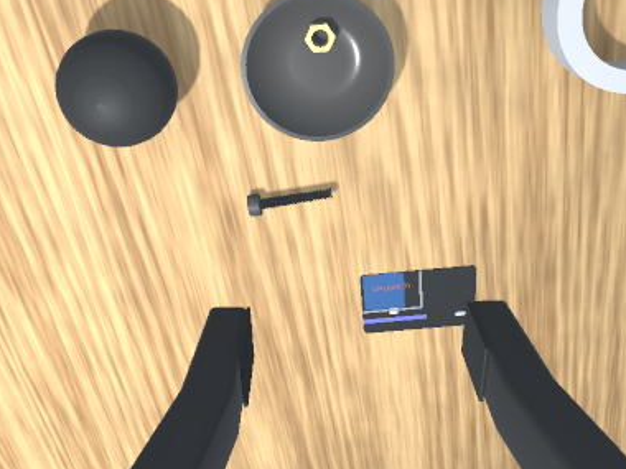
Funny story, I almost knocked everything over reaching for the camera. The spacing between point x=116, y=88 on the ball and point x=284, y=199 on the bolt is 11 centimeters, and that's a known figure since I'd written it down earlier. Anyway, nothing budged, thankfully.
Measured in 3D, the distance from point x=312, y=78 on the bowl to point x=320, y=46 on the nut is 2 centimeters.
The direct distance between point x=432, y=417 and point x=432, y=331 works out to 7 centimeters.
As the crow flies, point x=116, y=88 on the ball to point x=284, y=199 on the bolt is 11 centimeters.
